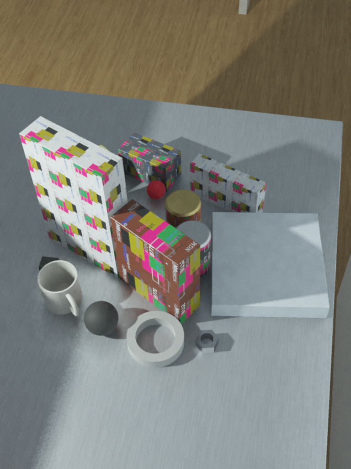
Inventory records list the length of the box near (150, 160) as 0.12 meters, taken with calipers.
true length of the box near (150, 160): 0.12 meters.
